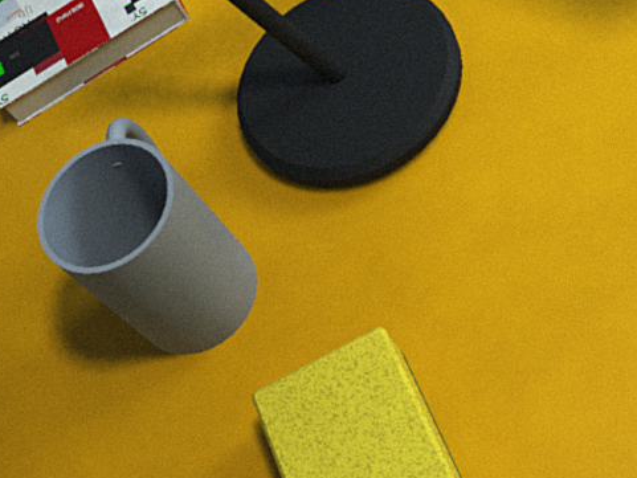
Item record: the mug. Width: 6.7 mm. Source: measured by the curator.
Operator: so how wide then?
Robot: 6.7 mm can't be right. It looks like about 6.7 cm.
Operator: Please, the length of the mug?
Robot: 12.2 cm
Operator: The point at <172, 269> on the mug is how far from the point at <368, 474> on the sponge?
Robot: 13.4 cm
